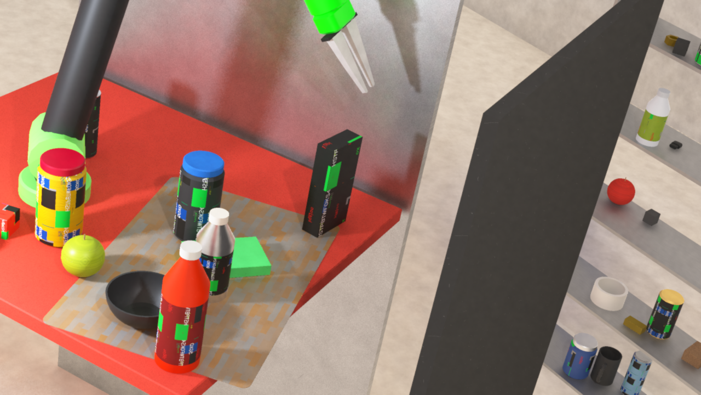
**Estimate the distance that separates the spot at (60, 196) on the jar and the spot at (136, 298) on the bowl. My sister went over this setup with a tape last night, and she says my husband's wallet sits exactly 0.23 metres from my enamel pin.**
0.21 metres

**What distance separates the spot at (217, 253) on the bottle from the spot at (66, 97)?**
0.38 metres

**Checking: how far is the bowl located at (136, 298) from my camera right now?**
1.79 metres

